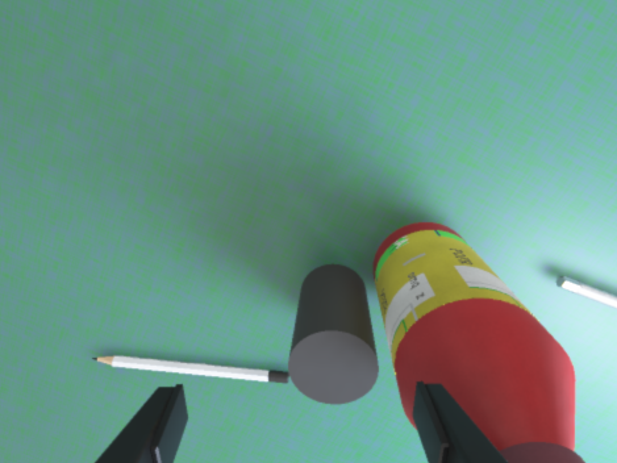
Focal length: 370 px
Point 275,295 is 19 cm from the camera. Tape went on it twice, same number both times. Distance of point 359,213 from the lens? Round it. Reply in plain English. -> The camera is 17 cm from point 359,213.
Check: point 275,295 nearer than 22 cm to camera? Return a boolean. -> True
